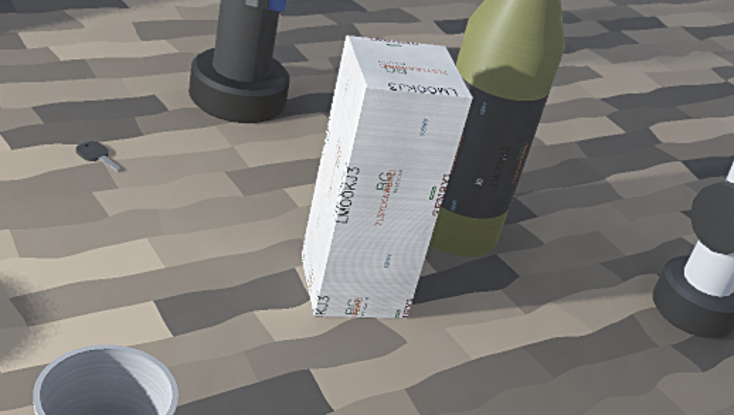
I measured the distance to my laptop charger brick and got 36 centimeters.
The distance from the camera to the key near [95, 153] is 84.3 centimeters.
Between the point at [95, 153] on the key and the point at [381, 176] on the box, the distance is 29.4 centimeters.
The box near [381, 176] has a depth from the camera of 67 centimeters.
